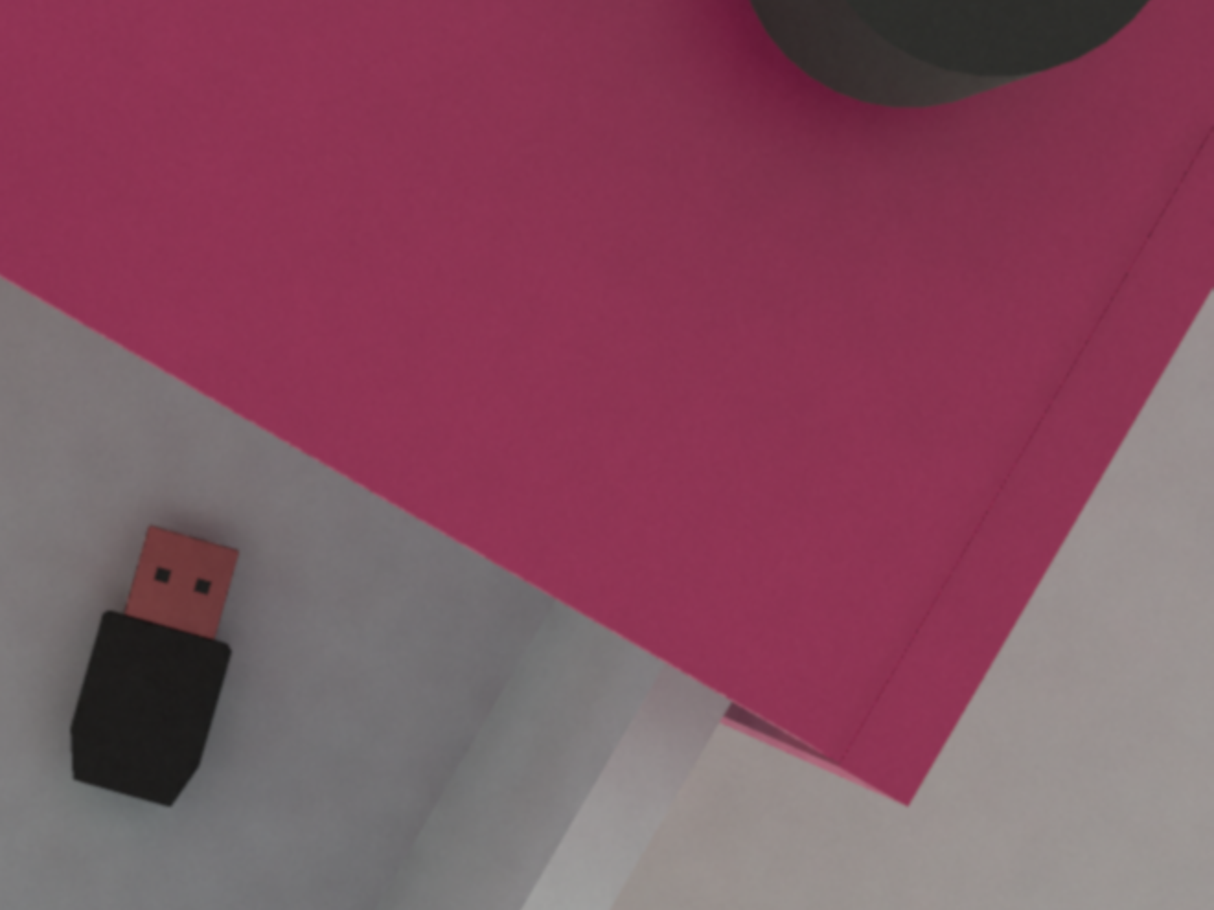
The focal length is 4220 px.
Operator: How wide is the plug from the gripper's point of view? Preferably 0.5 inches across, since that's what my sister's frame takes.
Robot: The plug has a width of 0.7 inches.
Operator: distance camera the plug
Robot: The range from the camera to the plug is 21.1 inches.
